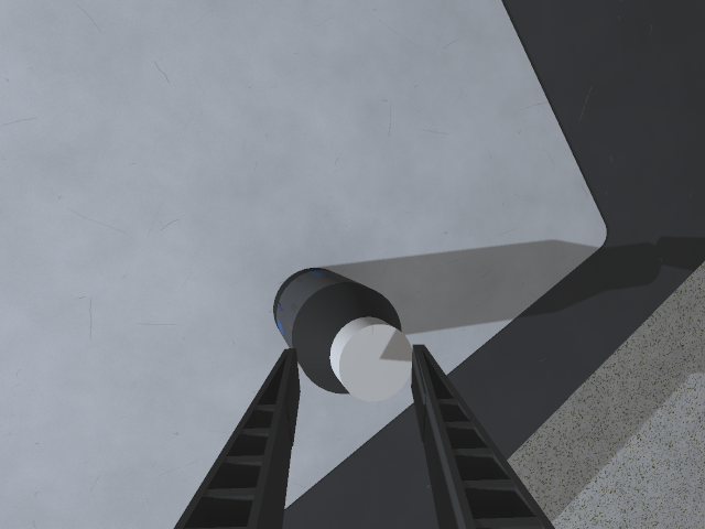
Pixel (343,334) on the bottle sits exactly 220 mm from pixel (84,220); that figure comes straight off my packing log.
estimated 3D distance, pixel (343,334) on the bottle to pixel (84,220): 220 mm.
